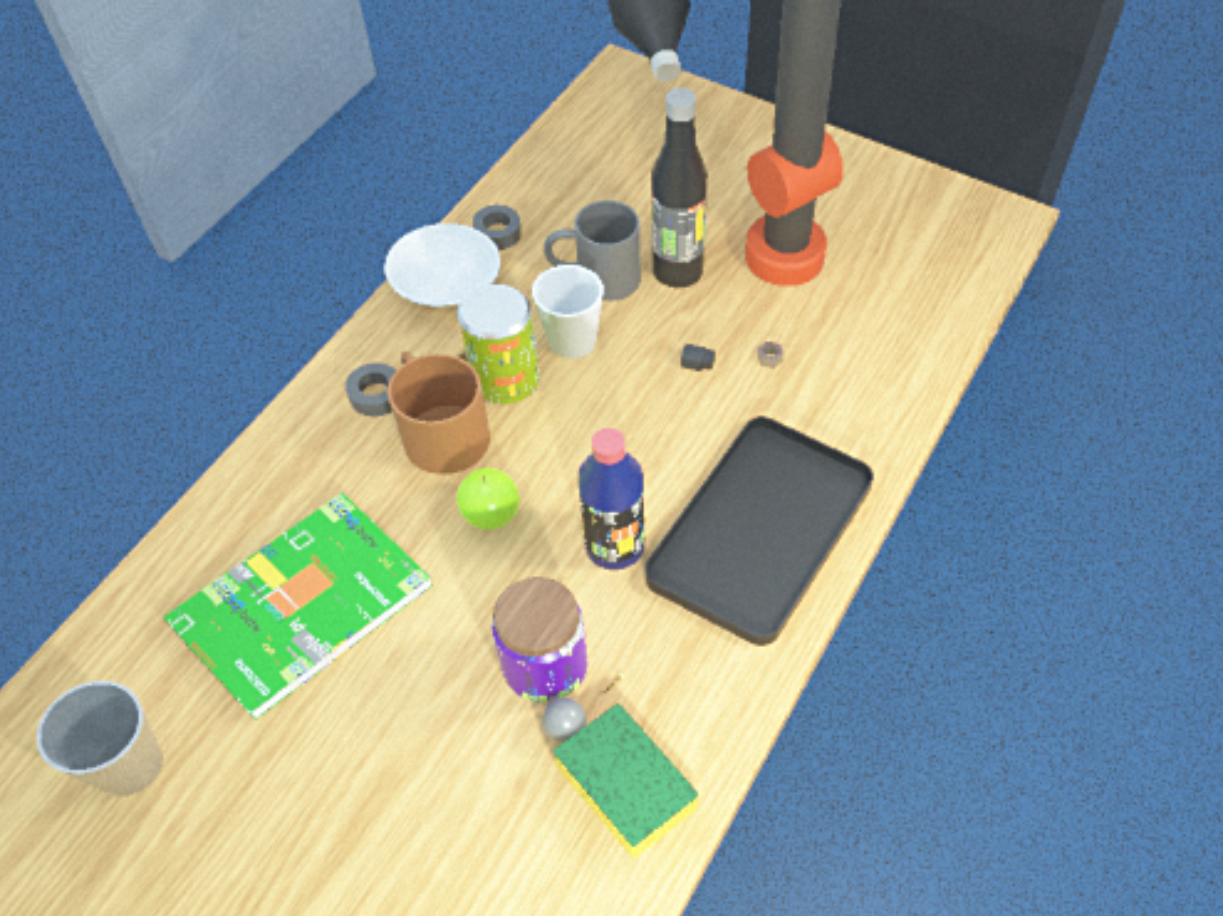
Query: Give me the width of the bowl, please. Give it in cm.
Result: 12.5
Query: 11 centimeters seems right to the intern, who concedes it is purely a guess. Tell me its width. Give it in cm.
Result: 12.5
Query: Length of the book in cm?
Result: 20.4
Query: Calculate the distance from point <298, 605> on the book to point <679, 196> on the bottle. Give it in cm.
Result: 57.5
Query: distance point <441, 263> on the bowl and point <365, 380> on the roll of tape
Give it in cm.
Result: 19.3
